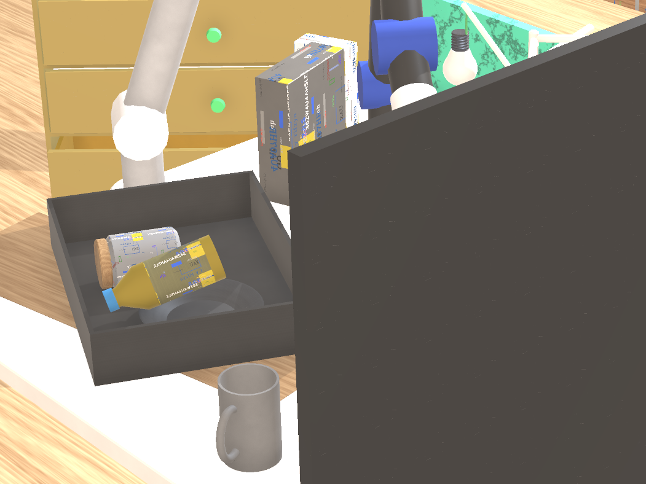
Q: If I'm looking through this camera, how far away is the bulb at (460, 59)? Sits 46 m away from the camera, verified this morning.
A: 46 m can't be right. It looks like about 2.7 m.
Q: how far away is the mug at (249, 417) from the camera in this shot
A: Looks like 2.2 m.
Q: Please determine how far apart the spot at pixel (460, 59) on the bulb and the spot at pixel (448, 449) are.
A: It's about 0.8 m.
